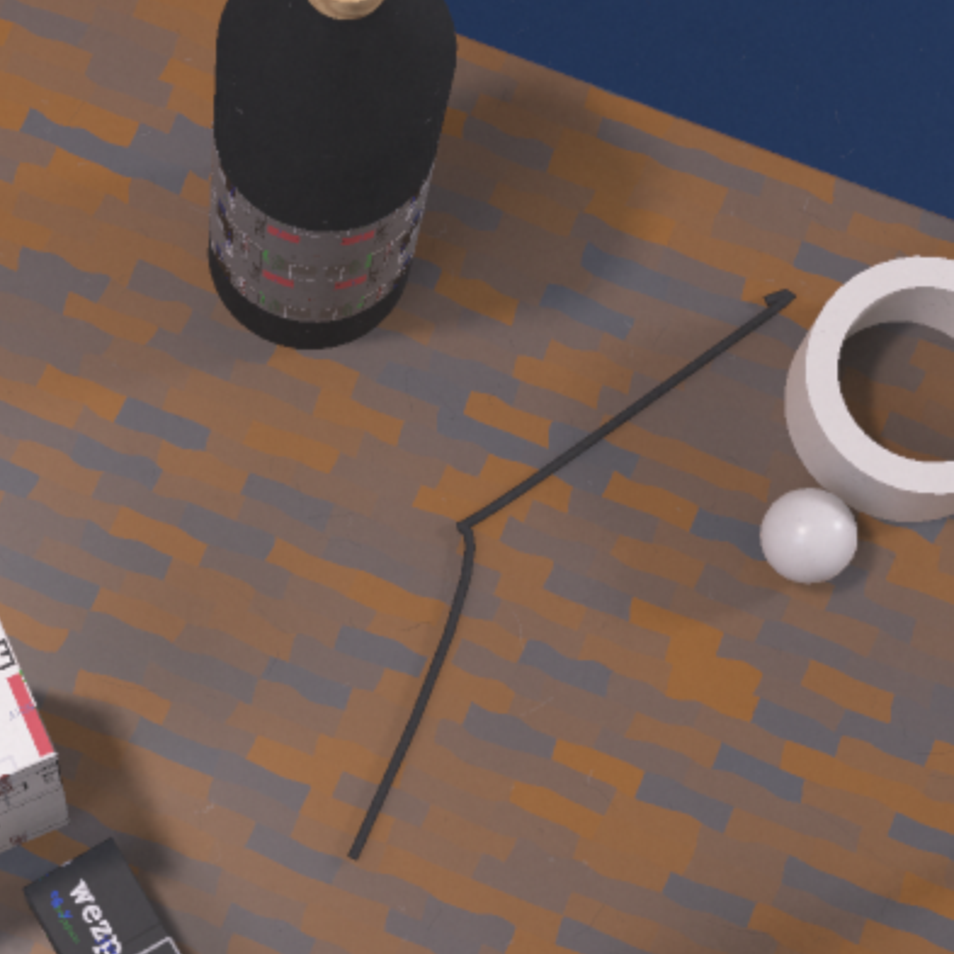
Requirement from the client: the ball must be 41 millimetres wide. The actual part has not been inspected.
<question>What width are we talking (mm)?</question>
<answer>The width across the ball works out to 38 millimetres.</answer>
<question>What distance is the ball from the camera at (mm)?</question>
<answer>The depth of the ball is 1368 millimetres.</answer>
